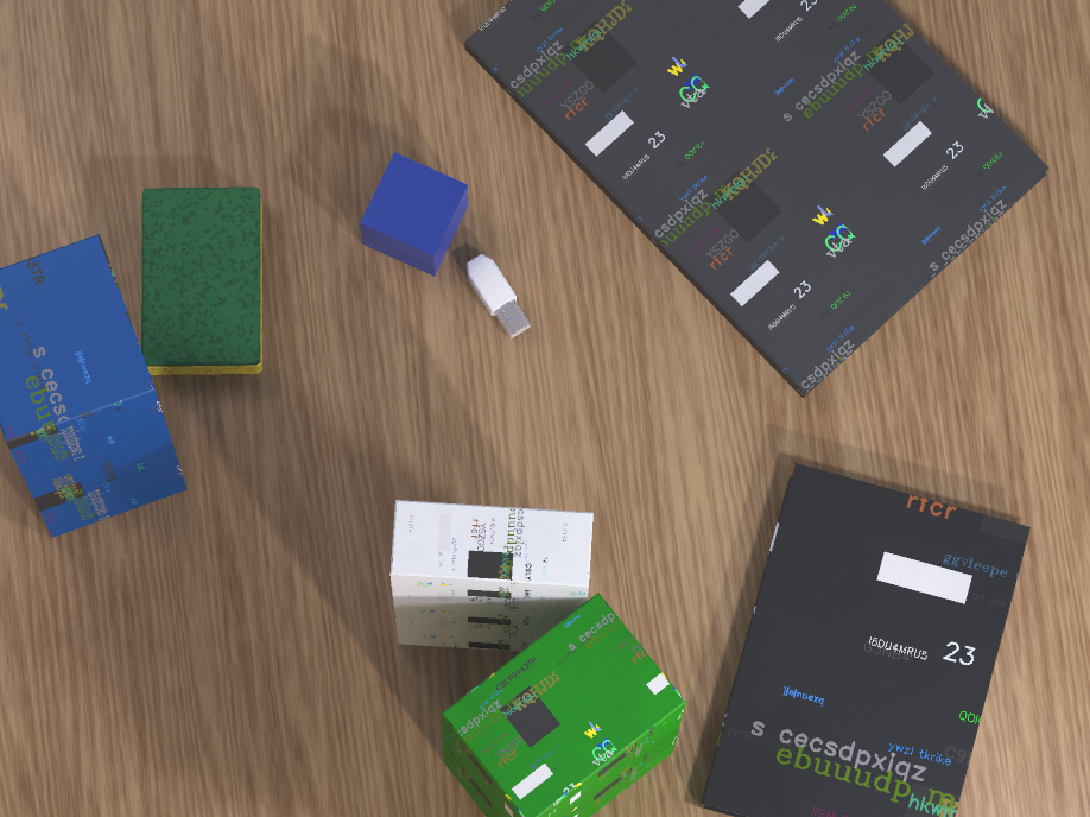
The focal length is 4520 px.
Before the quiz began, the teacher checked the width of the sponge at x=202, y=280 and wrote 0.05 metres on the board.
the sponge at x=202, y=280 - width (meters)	0.05
